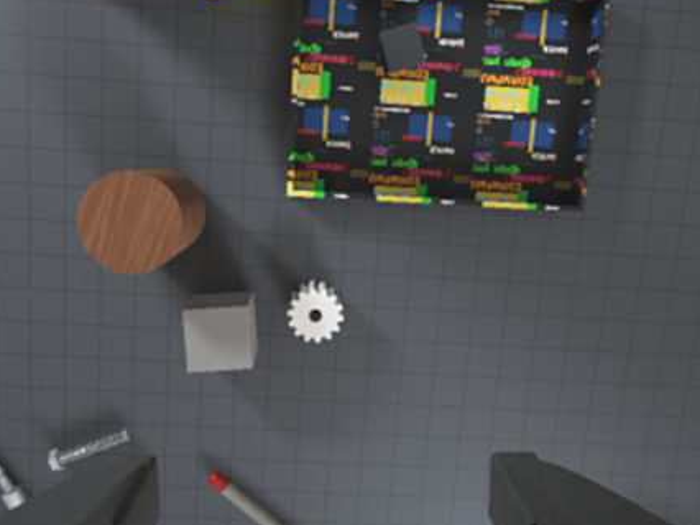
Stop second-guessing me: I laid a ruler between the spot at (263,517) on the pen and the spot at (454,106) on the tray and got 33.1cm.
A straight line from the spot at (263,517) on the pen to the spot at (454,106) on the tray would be 33.1cm long.
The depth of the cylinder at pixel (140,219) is 31.5cm.
